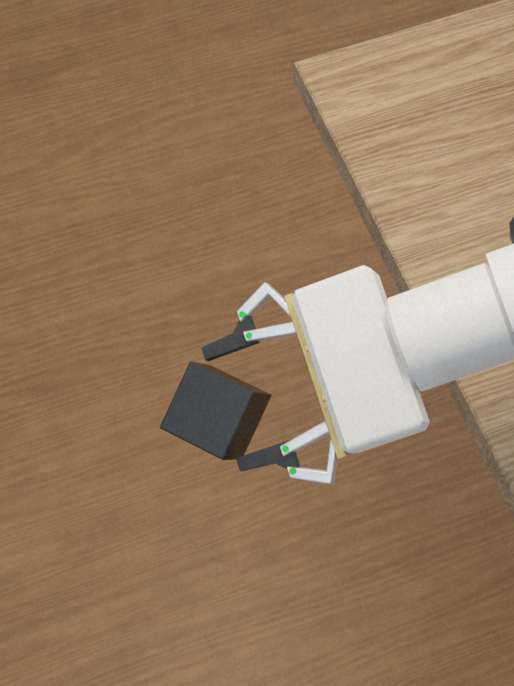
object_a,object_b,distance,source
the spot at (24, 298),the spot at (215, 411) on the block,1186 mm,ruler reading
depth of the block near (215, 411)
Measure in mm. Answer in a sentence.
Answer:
The depth is 755 mm.
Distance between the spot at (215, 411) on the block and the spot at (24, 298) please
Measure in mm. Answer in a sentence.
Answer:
It's 1186 mm.
